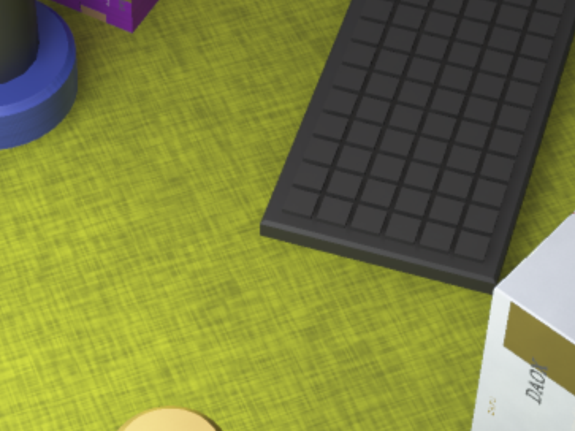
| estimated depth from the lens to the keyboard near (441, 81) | 1218 millimeters |
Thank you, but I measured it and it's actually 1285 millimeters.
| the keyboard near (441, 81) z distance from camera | 1285 millimeters |
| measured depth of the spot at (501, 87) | 1283 millimeters |
